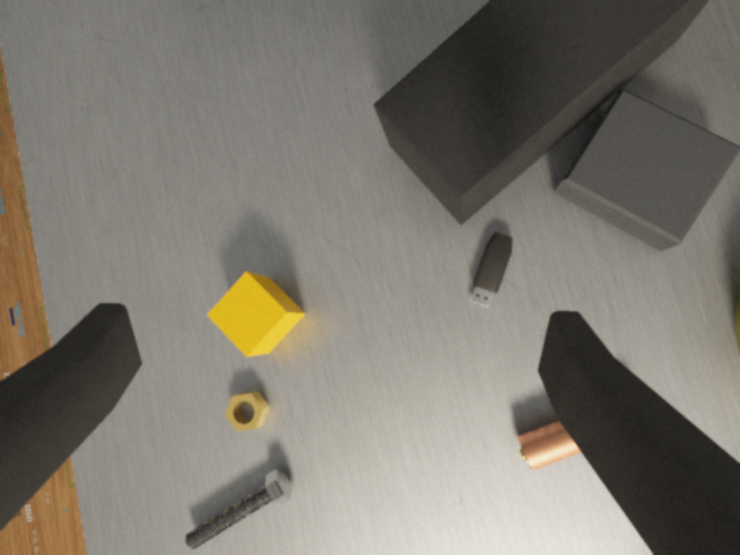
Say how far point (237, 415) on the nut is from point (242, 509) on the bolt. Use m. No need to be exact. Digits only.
0.04
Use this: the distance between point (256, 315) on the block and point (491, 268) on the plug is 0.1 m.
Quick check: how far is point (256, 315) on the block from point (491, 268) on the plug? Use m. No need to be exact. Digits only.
0.1
